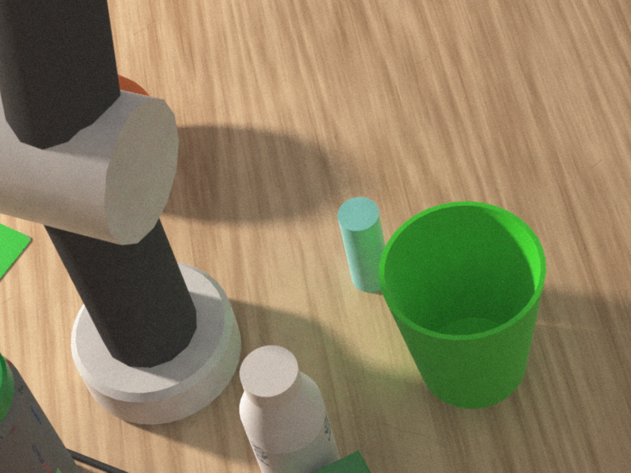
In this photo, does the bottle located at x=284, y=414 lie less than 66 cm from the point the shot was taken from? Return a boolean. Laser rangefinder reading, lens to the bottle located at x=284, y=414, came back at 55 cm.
true
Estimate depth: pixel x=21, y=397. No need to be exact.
55 cm
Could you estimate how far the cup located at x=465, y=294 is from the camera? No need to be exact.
63 cm
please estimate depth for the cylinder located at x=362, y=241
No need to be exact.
63 cm
